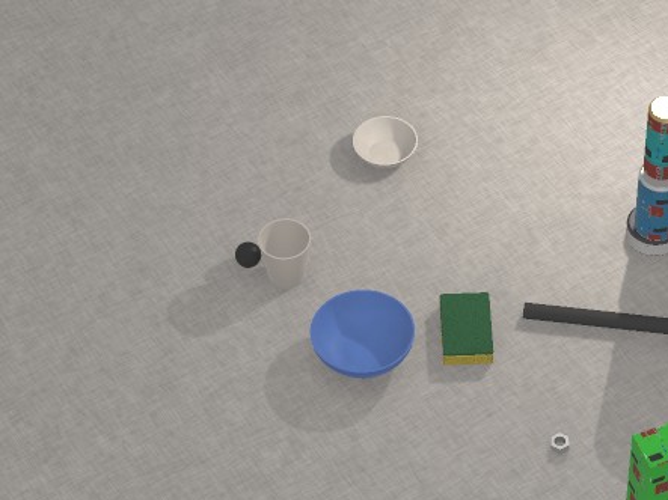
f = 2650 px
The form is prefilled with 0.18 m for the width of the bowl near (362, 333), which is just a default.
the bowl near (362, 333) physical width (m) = 0.15
